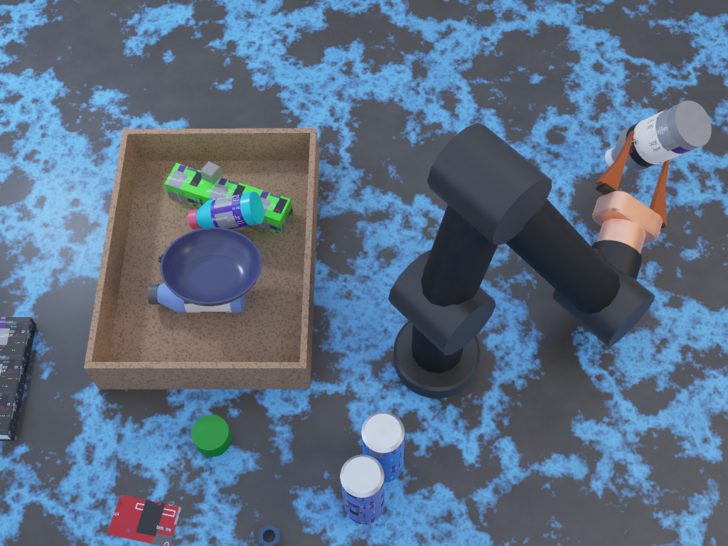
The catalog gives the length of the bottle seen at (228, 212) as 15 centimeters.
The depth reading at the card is 166.9 centimeters.
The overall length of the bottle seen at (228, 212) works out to 15 centimeters.
